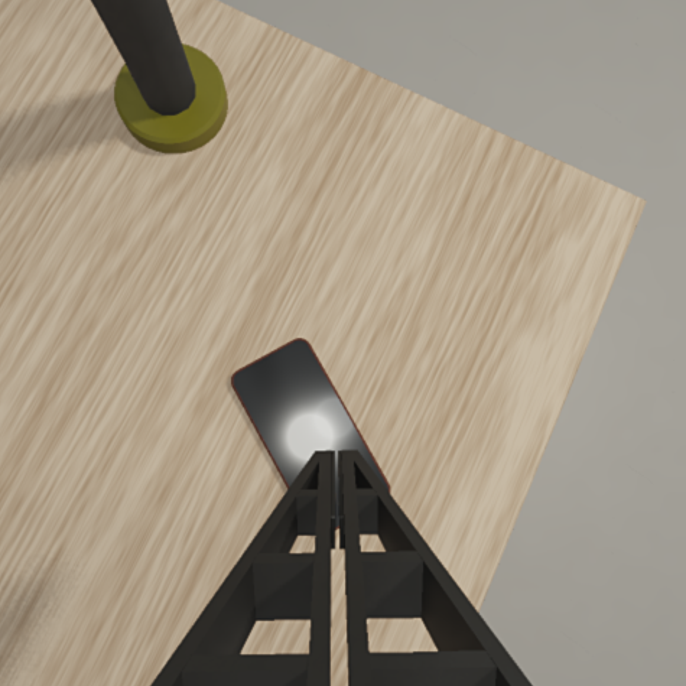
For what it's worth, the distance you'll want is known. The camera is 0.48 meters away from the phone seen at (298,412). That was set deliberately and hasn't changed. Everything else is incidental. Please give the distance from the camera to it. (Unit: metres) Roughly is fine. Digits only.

0.48

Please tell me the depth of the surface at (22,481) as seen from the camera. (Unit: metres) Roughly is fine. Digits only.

0.47

